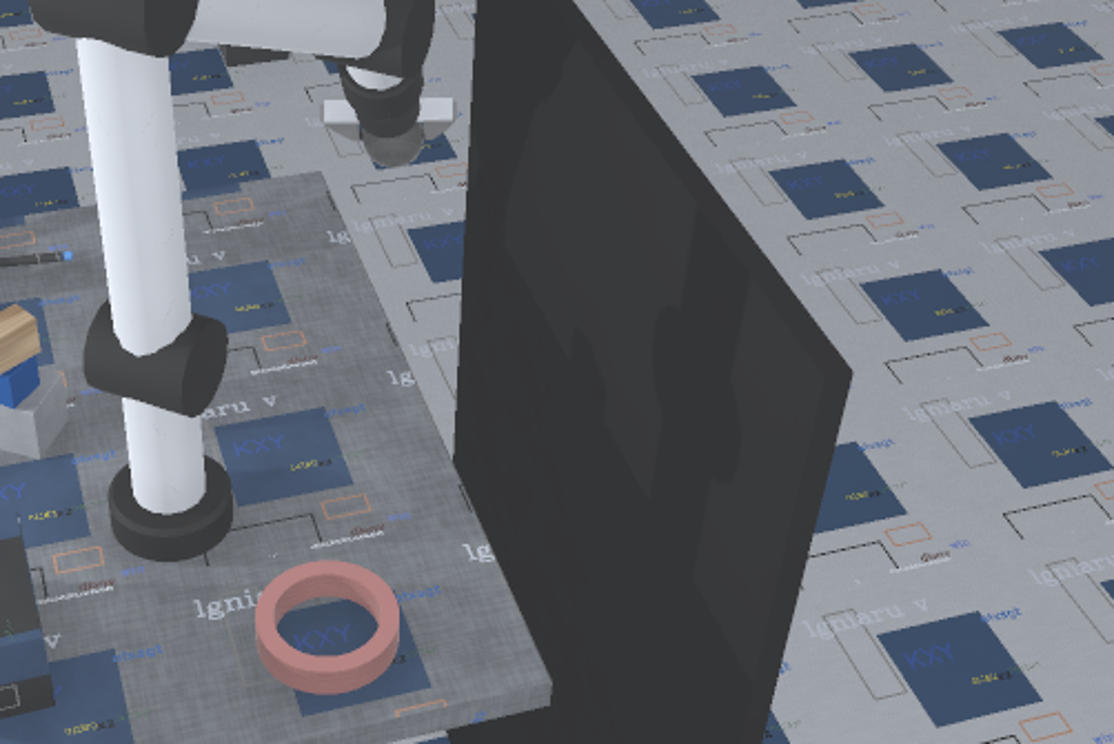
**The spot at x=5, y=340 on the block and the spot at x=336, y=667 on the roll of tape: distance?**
Just about 36.1cm.

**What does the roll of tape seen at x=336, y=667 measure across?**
Around 10cm, I'd say.

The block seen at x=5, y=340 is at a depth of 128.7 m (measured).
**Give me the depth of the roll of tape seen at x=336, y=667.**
About 116.4cm from the camera.

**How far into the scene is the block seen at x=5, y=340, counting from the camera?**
It looks closer to 128.7cm, so I'd double-check that 128.7 m.

